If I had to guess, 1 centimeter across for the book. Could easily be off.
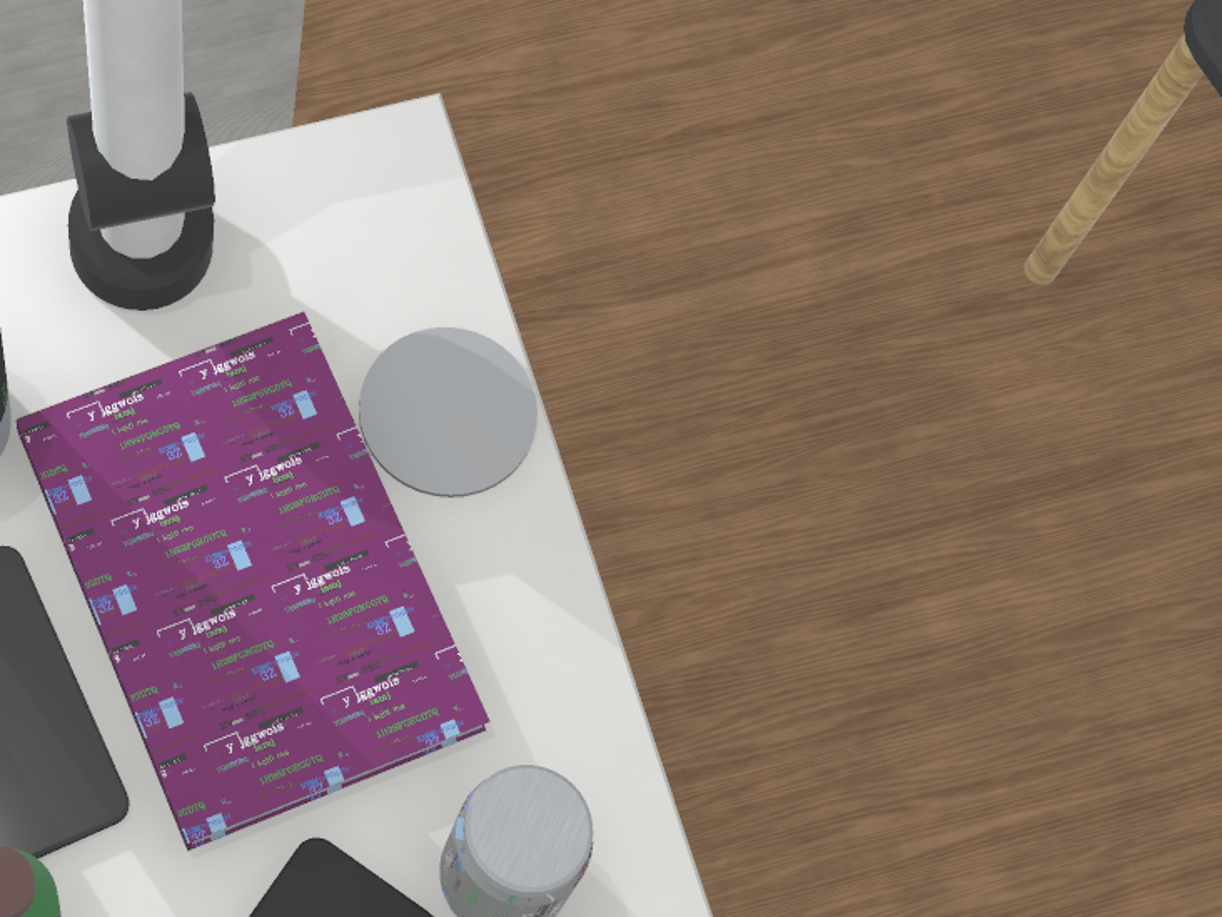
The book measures 15 centimeters across.
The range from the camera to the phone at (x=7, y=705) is 140 centimeters.
